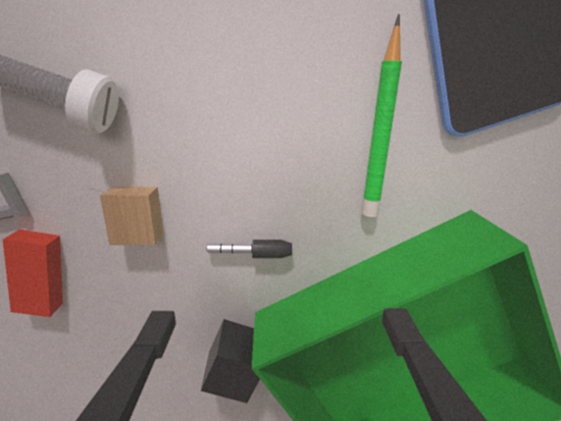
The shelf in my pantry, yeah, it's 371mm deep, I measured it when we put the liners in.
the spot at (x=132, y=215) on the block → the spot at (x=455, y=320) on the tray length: 240mm
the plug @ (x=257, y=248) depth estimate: 204mm
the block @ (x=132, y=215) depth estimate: 188mm
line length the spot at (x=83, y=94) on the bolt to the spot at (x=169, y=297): 143mm
